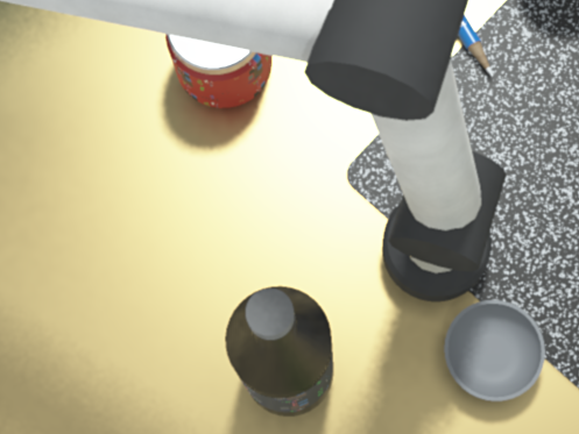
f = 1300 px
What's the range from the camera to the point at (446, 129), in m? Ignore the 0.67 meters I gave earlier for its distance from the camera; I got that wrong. 0.772 meters
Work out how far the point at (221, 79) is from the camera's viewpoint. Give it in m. 1.096 meters
